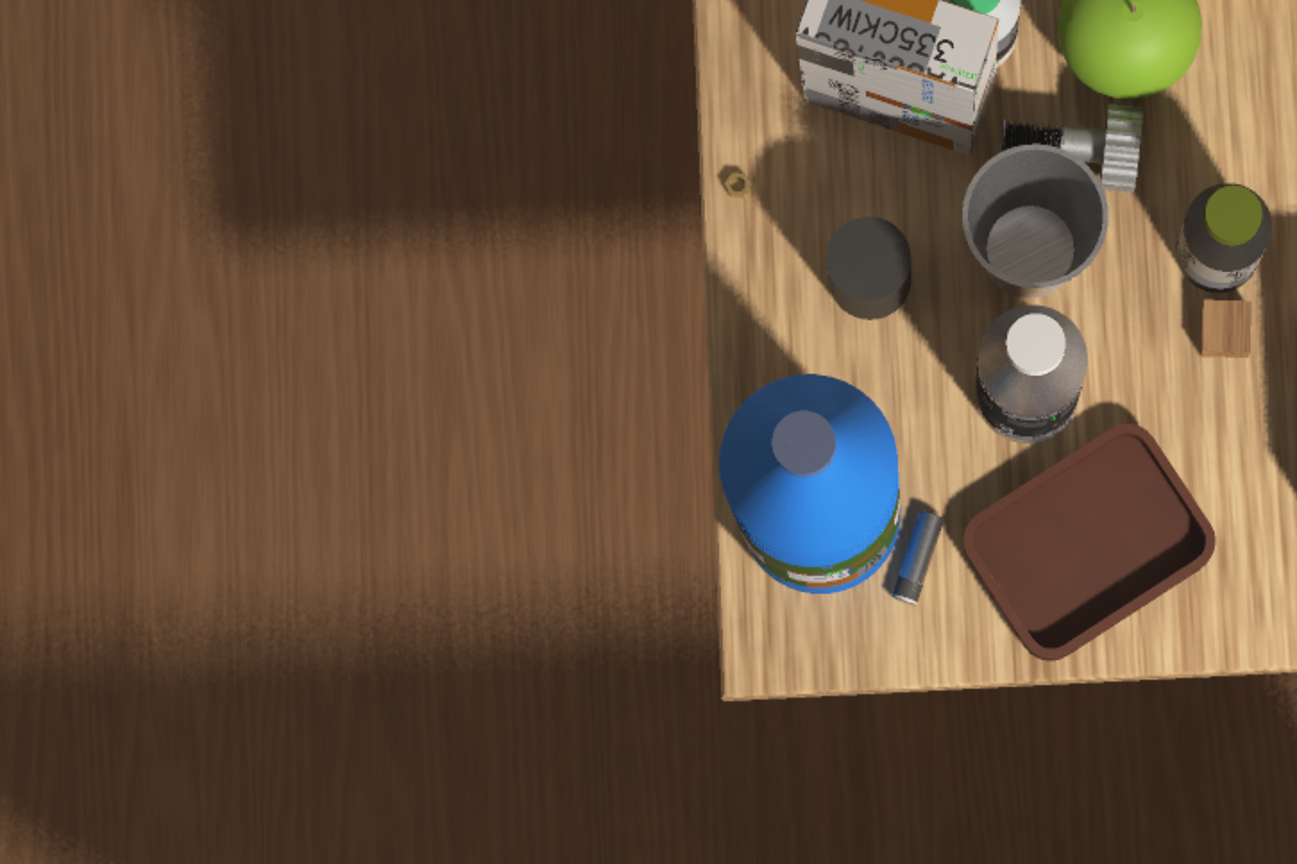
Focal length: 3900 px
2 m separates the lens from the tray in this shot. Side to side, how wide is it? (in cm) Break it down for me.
Distance ~ 200.0 cm, as given
Edge pixels: (995, 602), (1181, 482)
Size in the image = sqrt((1181 - 995)**2 + (602 - 482)**2) = 221 px
True size = distance * size in the image / focal length = 200.0 * 221 / 3900 = 11.3 cm
